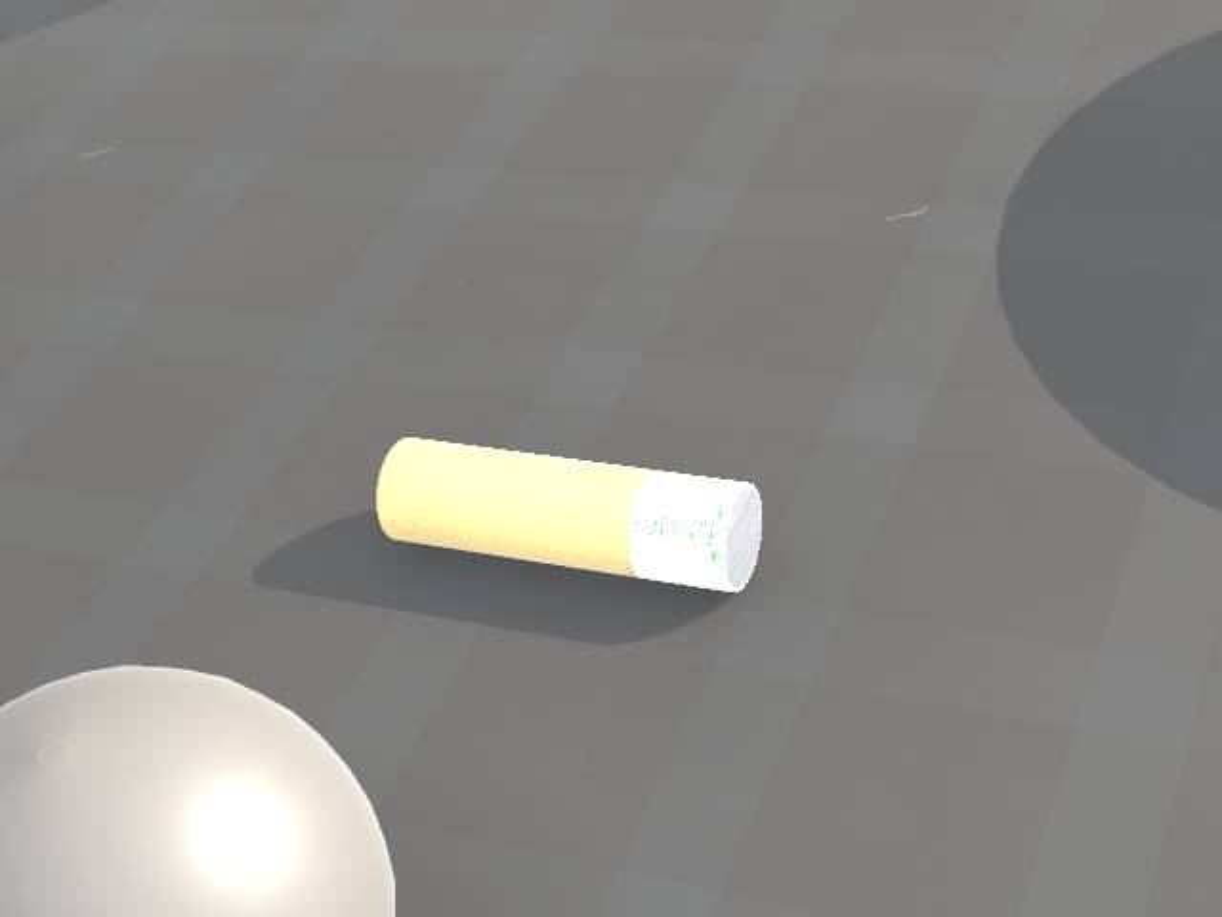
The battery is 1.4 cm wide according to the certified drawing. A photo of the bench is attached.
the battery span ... 5.4 cm
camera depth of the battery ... 27.6 cm
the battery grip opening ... 1.4 cm
